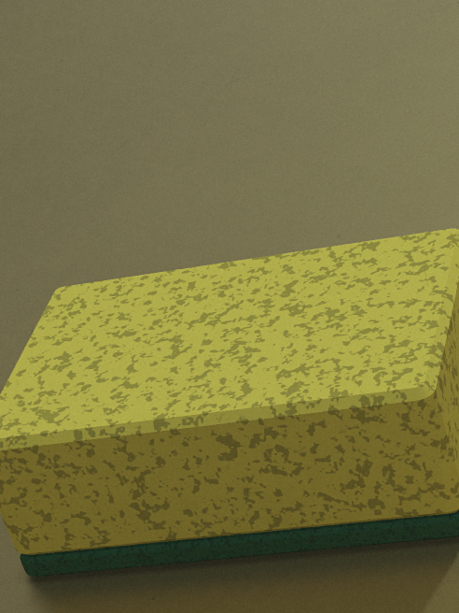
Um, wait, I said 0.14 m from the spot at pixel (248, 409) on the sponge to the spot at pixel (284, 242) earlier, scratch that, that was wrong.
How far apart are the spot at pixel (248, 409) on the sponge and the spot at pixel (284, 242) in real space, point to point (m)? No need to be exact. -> 0.16 m
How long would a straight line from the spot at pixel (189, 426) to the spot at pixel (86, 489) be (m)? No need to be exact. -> 0.03 m
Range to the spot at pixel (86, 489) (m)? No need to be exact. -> 0.45 m
